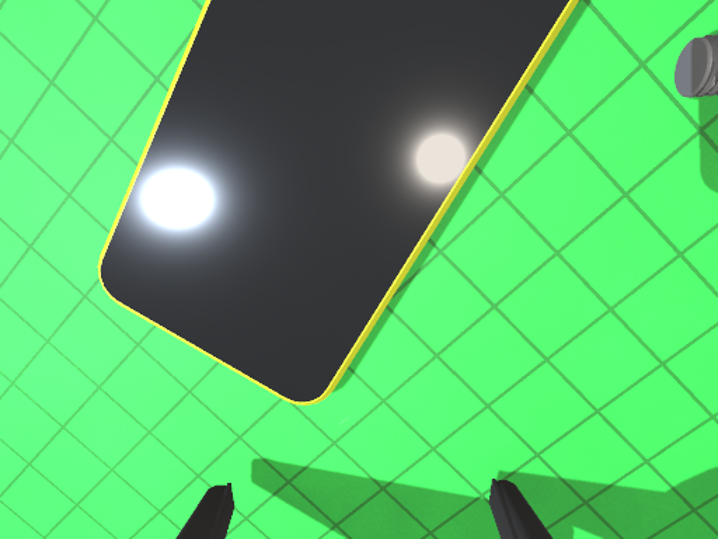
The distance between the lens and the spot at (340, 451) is 134 mm.
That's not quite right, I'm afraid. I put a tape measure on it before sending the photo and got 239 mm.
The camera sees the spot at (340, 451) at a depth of 239 mm.
